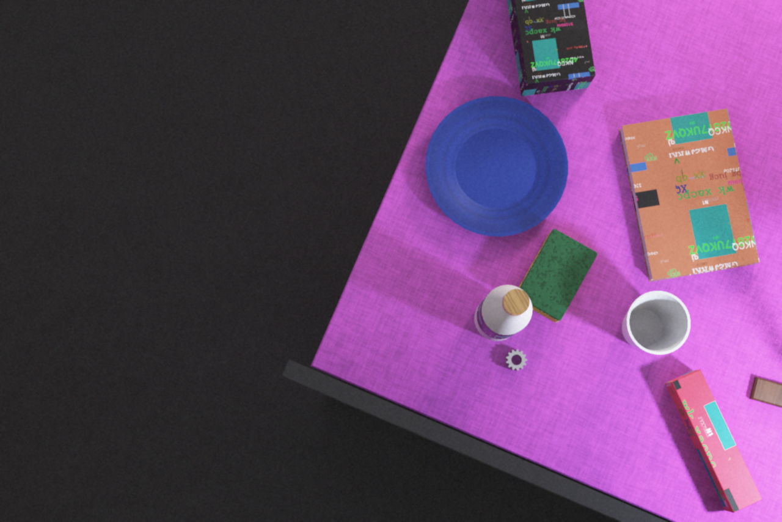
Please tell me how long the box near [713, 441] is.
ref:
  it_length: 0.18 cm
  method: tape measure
Roughly 0.18m. The 0.18 cm figure must have the wrong number or unit.

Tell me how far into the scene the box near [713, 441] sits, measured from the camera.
The box near [713, 441] sits about 1.54m away.

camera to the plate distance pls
I'd say 1.62m.

